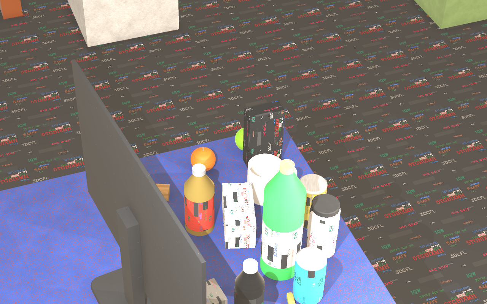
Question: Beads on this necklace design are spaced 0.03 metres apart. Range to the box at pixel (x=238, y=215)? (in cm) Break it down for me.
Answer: True size ~ 7.3 cm
Edges: (222, 216), (255, 214)
Size in pixels = sqrt((255 - 222)**2 + (216 - 214)**2) = 33 px
Focal length ~ 920 px
Depth = focal length * true size / size in pixels = 920 * 7.3 / 33 = 203.5 cm
